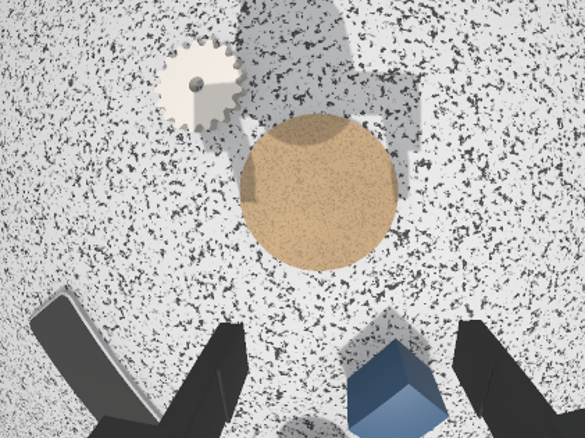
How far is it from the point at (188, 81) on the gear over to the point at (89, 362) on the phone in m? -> 0.231 m
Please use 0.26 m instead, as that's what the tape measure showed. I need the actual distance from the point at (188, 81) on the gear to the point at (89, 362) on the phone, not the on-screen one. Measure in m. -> 0.26 m
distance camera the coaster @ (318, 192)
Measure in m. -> 0.234 m
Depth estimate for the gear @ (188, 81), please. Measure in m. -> 0.222 m
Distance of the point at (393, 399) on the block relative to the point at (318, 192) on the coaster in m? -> 0.141 m
